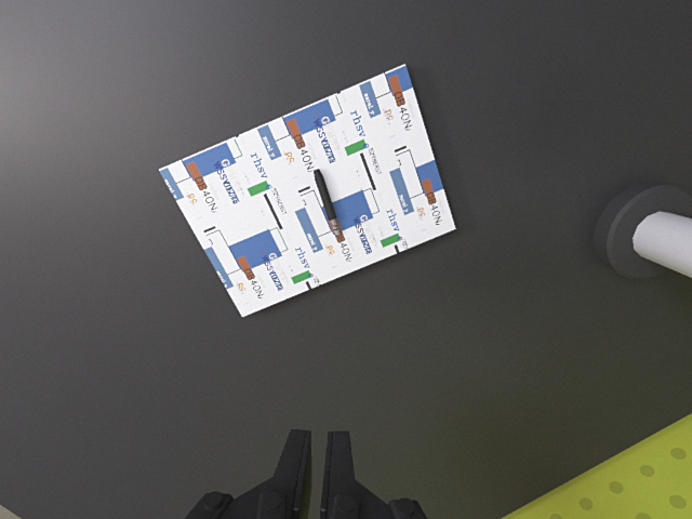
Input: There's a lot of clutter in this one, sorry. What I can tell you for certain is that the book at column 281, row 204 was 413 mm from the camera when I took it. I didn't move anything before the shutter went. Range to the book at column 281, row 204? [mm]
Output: 413
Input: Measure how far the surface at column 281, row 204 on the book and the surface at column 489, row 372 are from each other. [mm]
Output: 360
